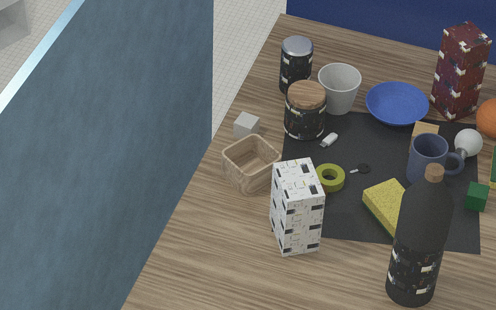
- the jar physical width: 0.08 m
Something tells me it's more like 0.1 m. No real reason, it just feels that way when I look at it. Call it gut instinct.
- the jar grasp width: 0.08 m
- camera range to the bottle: 1.89 m
